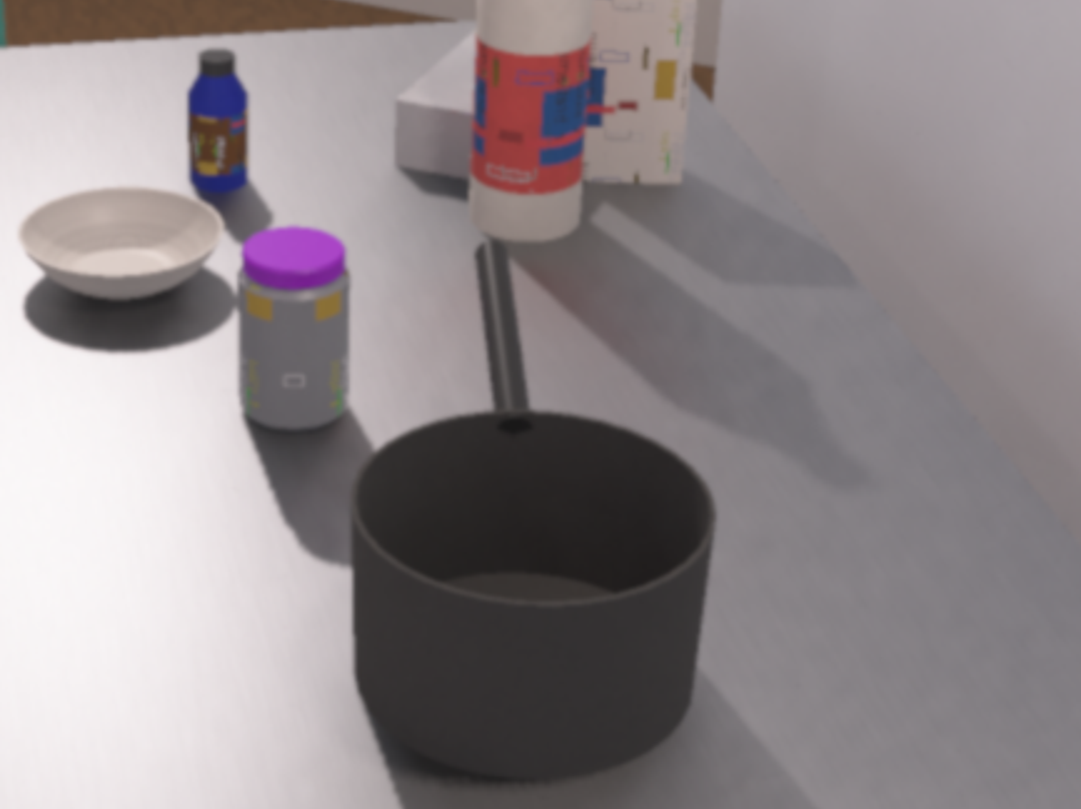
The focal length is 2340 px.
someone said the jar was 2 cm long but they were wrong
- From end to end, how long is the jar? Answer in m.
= 0.13
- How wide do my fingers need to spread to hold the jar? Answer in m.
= 0.07
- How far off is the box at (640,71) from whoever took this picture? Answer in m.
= 1.88
